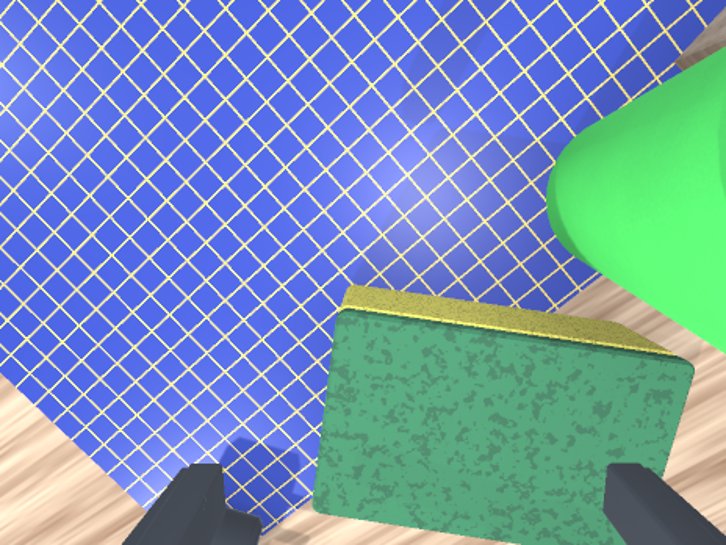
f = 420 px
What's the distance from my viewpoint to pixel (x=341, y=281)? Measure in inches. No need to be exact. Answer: 7
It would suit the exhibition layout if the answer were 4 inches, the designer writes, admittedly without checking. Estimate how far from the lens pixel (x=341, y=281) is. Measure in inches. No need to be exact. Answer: 7
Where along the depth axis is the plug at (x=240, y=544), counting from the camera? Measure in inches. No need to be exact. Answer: 7
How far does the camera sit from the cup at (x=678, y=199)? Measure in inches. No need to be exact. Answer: 3
